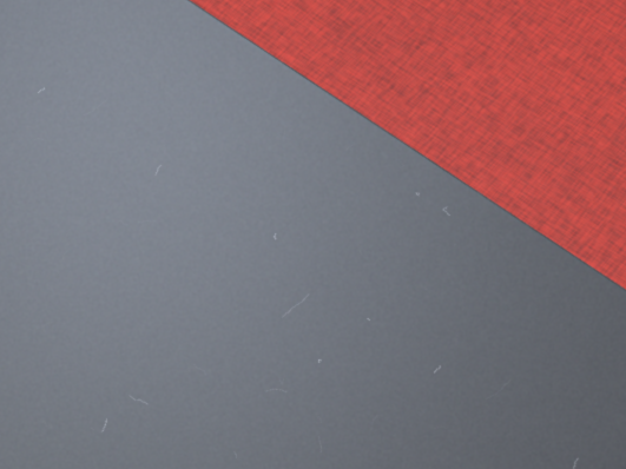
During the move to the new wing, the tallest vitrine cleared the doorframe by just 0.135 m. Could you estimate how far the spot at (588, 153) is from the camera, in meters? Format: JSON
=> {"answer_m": 1.745}
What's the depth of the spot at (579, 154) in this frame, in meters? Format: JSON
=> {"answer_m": 1.744}
